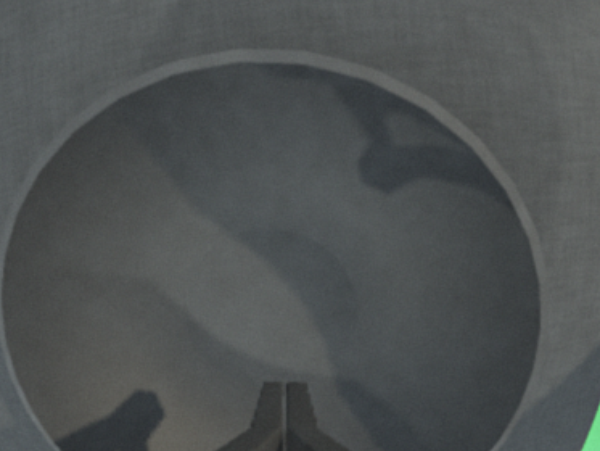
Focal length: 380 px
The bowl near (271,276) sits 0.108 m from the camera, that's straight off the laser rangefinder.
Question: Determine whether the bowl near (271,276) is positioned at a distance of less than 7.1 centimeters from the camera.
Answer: No

